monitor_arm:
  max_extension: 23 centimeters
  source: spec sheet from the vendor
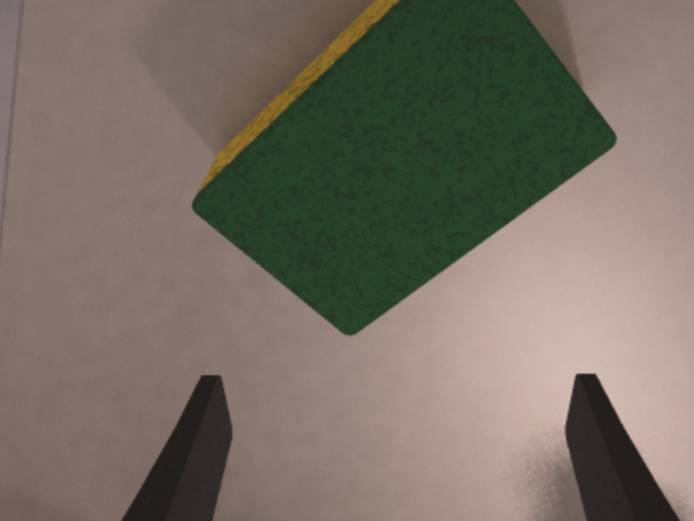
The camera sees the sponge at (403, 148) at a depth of 17 centimeters.
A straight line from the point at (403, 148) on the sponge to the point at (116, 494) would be 23 centimeters long.
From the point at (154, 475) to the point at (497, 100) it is 12 centimeters.
